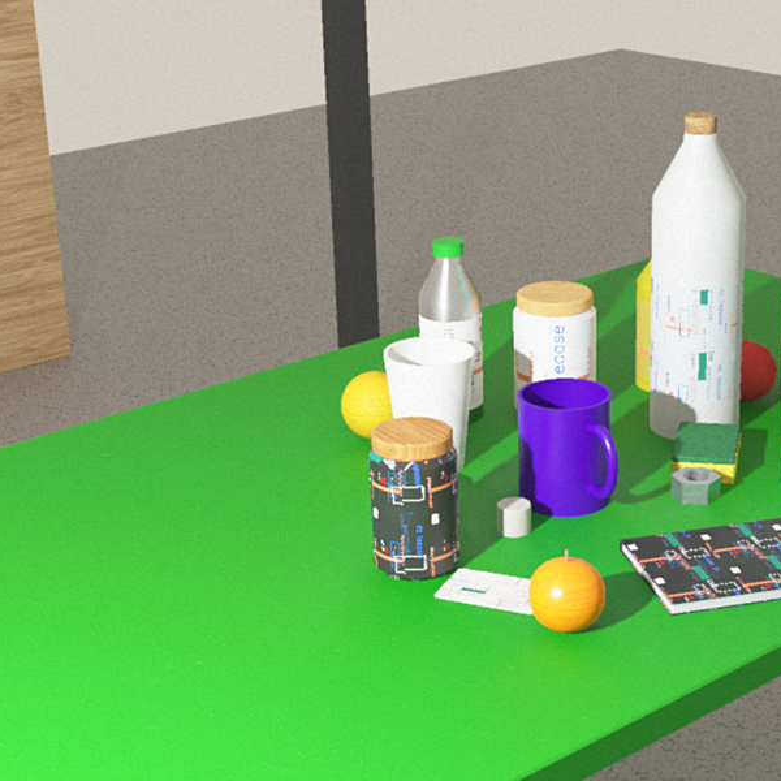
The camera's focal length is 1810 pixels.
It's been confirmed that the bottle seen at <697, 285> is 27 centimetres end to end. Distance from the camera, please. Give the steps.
Physical size ≈ 27.0 cm (as stated)
Edges: (695, 421), (700, 113)
Apparent size = sqrt((700 - 695)^2 + (421 - 113)^2) = 308 px
Distance = focal length * physical size / apparent size = 1810 * 27.0 / 308 = 158.7 cm
